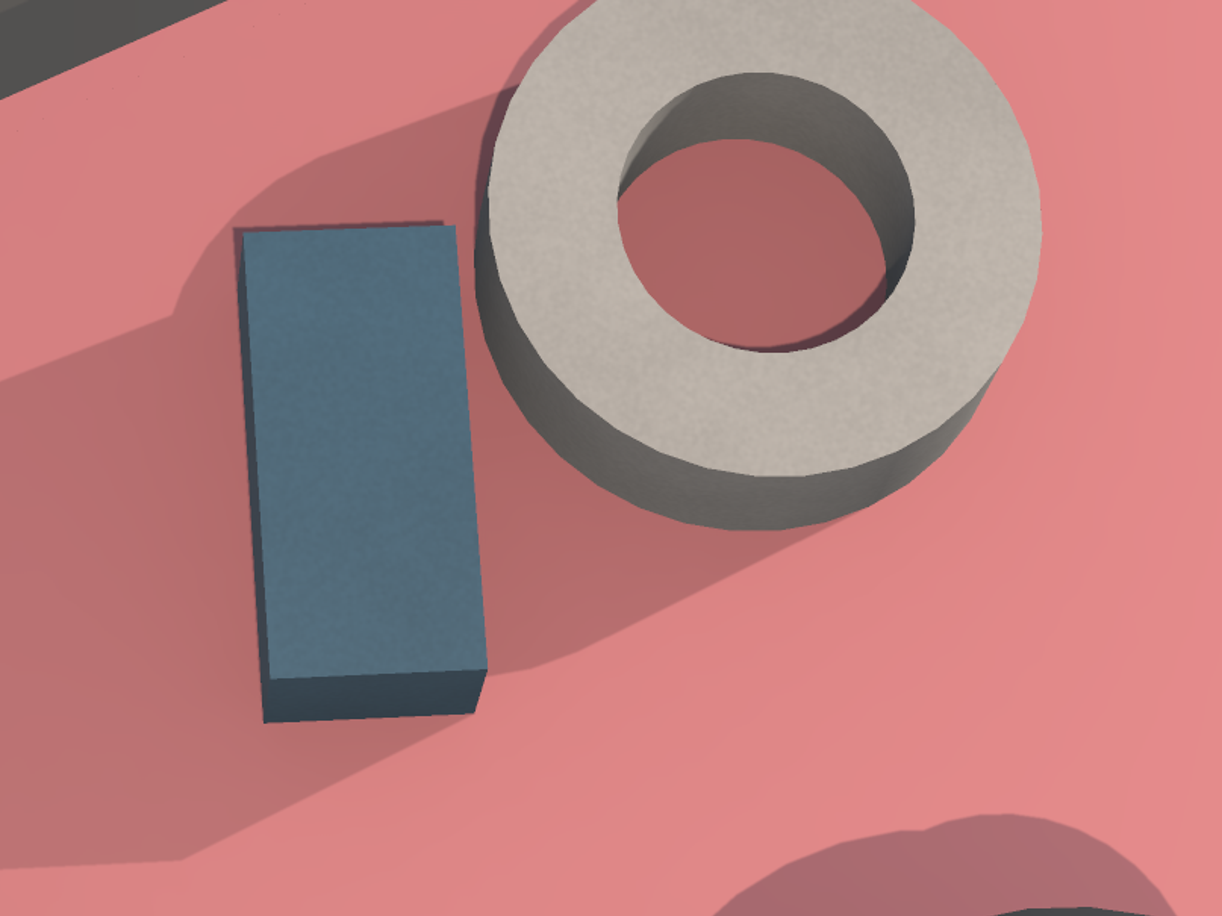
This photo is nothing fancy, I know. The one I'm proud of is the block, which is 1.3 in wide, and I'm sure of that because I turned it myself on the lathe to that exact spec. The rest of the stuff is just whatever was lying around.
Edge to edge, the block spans 1.3 in.
